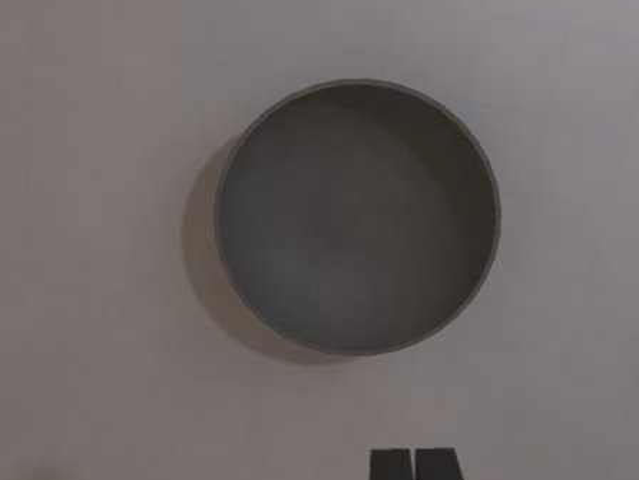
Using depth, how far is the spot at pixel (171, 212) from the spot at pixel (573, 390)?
The 3D distance between the spot at pixel (171, 212) and the spot at pixel (573, 390) comes to 283 millimeters.
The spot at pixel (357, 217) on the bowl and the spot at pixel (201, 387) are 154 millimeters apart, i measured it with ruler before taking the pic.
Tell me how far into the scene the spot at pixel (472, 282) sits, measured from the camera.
Seen from the camera, the spot at pixel (472, 282) lies at a depth of 394 millimeters.
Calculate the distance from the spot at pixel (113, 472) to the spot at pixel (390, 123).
Going straight from the spot at pixel (113, 472) to the spot at pixel (390, 123) covers 298 millimeters.
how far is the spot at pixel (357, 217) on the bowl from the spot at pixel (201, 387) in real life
The straight-line distance between the spot at pixel (357, 217) on the bowl and the spot at pixel (201, 387) is 154 millimeters.
